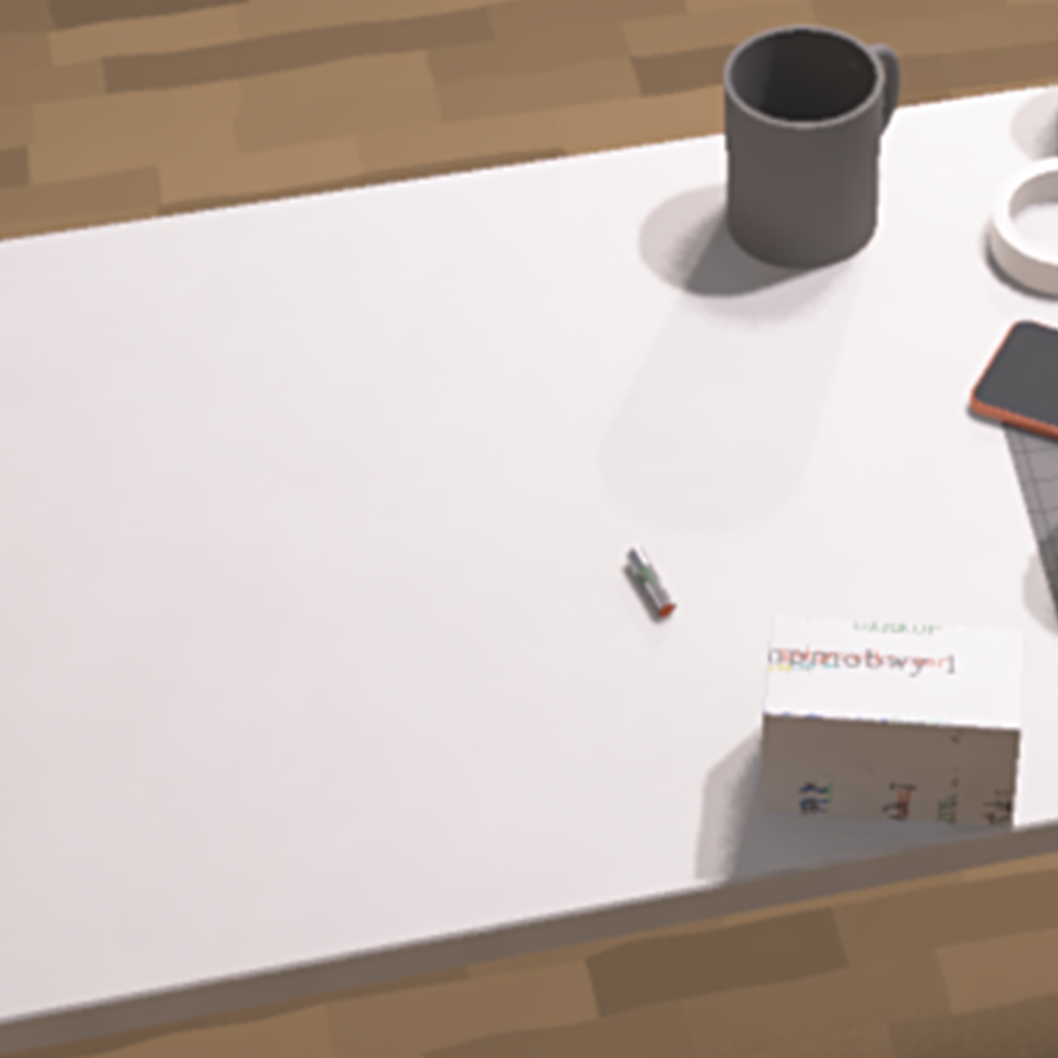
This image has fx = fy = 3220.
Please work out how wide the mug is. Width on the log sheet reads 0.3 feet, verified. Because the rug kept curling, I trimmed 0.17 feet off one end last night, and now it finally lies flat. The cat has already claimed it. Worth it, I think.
0.3 feet
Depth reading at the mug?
approx. 6.2 feet
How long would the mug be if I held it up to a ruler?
approx. 0.5 feet
